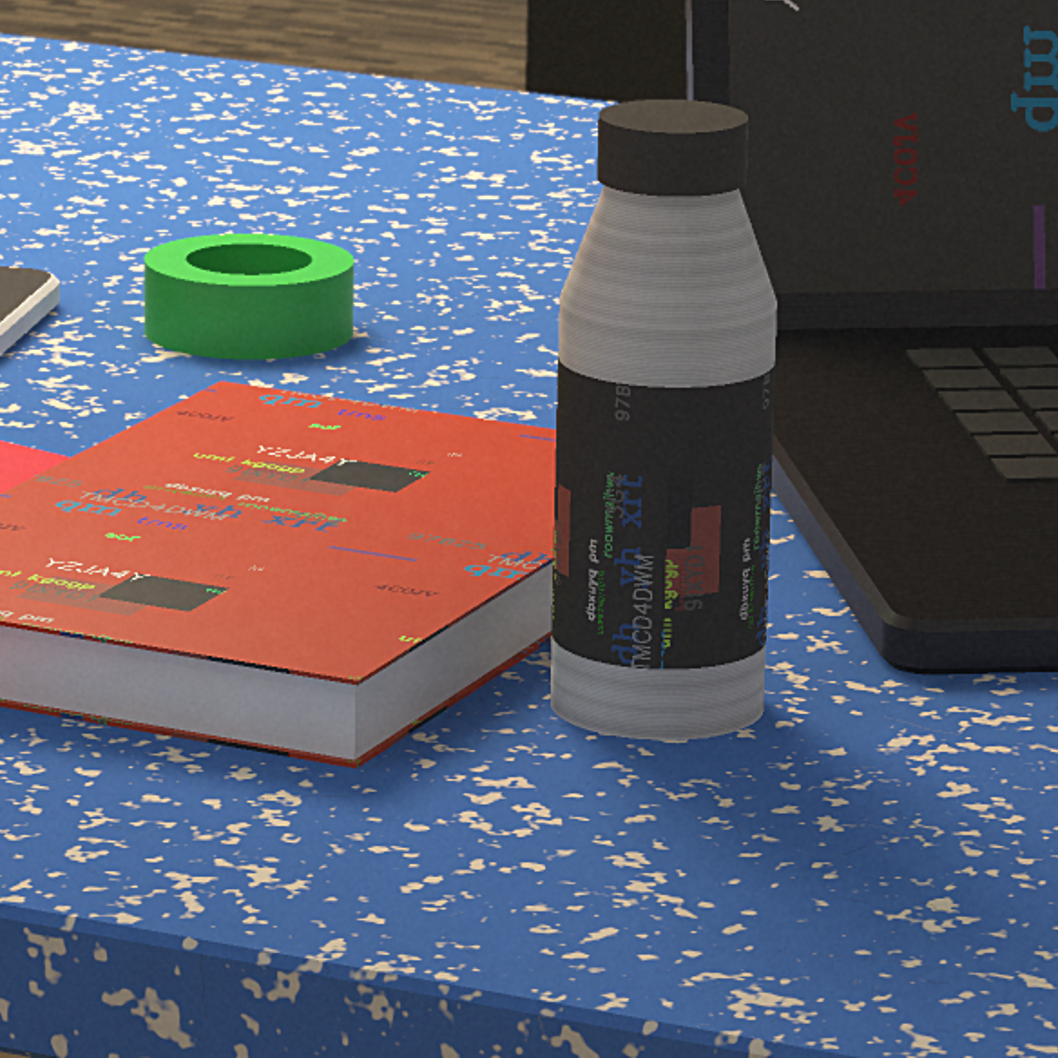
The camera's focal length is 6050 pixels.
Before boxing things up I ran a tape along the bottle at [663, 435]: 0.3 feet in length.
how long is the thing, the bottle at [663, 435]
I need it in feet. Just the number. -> 0.3
